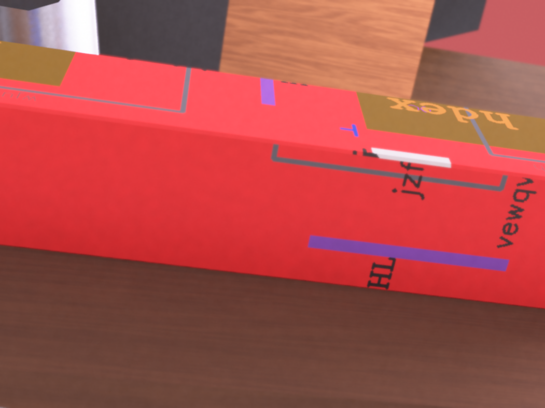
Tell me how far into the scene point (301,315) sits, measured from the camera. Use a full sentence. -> Along the camera's viewing axis, point (301,315) is 24.1 centimetres out.
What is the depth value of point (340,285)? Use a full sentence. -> The scene depth at point (340,285) is 25.6 centimetres.
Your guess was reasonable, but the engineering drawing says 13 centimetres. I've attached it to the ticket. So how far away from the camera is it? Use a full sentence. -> The camera sees point (340,285) at a depth of 13 centimetres.
